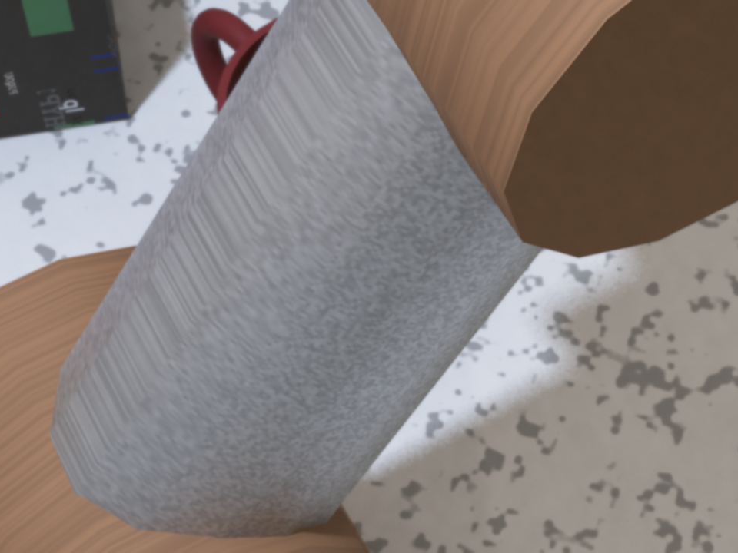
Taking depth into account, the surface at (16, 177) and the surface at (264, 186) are 346 mm apart.
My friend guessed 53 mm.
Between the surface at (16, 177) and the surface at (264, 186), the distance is 346 mm.
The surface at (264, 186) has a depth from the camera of 425 mm.
